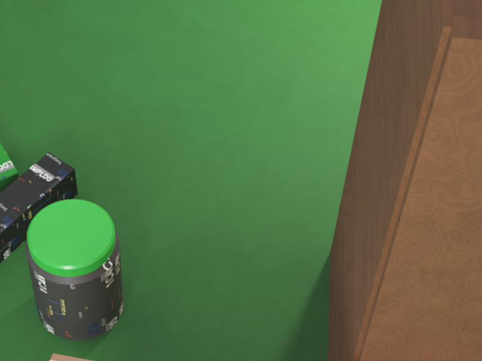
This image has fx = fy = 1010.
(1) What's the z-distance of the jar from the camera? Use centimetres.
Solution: Around 85 cm.
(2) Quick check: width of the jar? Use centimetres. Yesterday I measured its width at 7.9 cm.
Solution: 7.9 cm.
